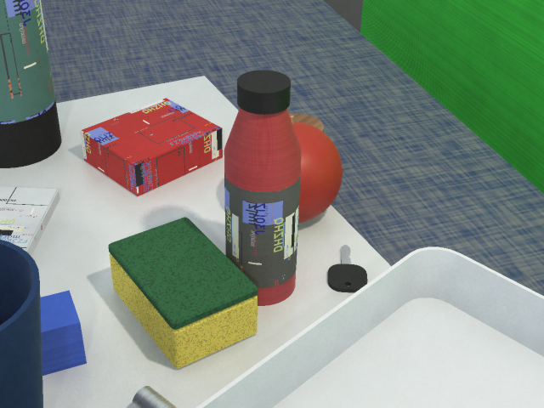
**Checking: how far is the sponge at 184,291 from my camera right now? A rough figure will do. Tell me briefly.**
That's 45 cm.

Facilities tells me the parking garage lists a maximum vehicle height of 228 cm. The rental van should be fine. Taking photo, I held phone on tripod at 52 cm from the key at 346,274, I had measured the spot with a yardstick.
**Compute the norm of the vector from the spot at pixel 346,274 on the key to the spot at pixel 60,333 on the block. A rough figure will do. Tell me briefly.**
Straight line: 19 cm.

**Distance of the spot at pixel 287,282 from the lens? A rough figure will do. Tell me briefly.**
The camera is 50 cm from the spot at pixel 287,282.

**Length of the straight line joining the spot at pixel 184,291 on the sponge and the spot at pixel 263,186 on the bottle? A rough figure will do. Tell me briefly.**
It comes to 8 cm.

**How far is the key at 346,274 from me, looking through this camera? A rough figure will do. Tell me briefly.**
The depth is 52 cm.

